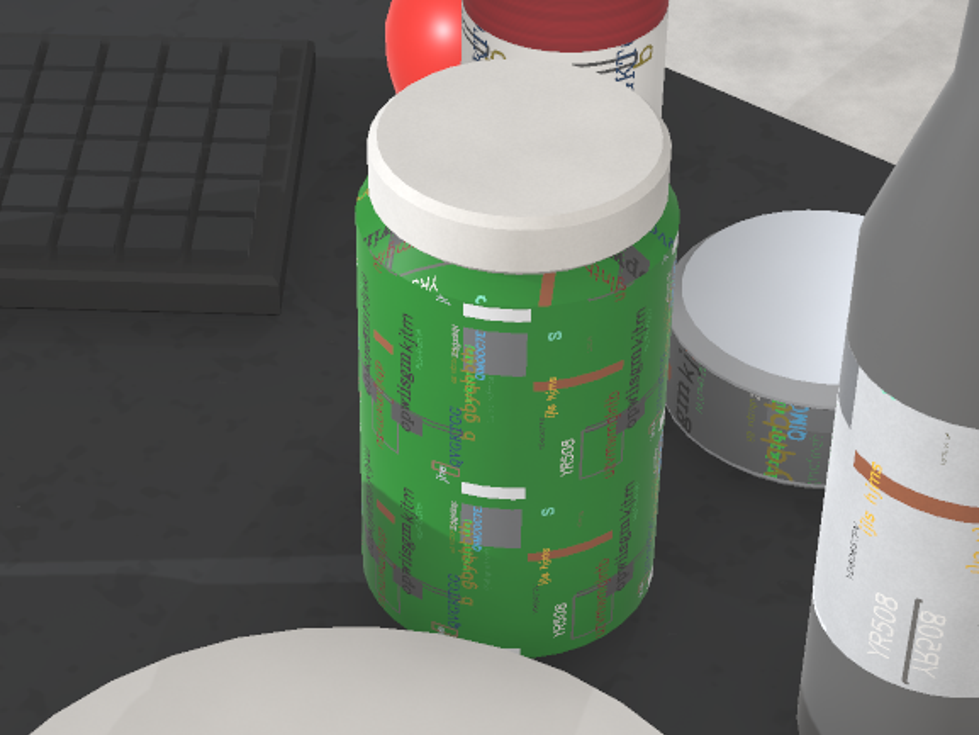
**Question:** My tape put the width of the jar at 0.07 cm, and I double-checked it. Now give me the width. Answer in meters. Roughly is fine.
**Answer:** Roughly 0.07 m. The 0.07 cm figure must have the wrong number or unit.

